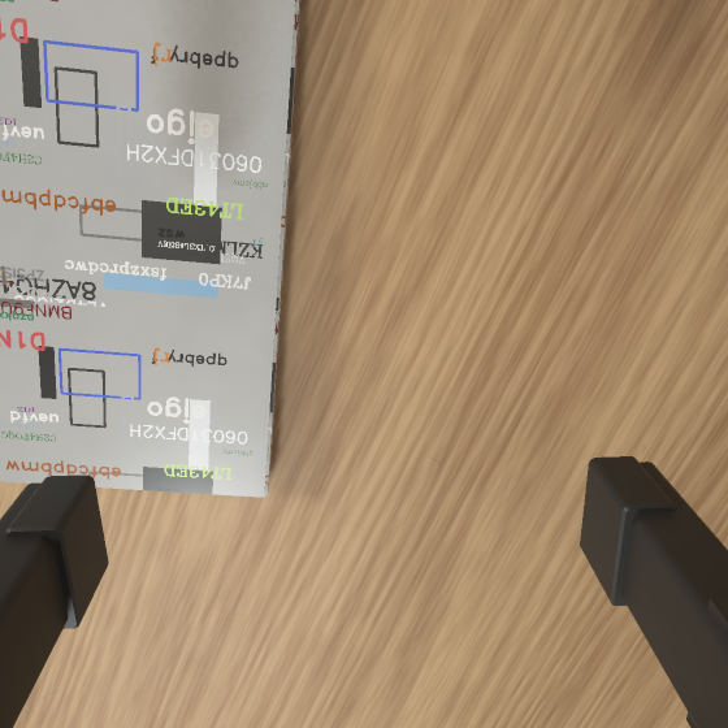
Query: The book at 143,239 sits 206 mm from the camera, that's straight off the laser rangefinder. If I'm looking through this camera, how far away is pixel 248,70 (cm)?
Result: 19.2
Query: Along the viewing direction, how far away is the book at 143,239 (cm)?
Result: 20.6
